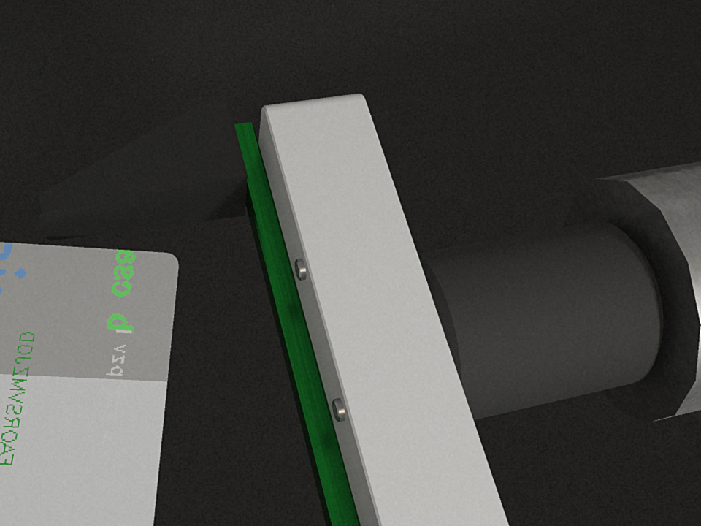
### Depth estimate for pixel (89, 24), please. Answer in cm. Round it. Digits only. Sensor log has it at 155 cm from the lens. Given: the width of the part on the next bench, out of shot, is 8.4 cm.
155

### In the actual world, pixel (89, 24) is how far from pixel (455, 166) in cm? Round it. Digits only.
70

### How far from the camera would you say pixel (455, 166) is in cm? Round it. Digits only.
139

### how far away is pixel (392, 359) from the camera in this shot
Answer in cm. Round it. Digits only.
19

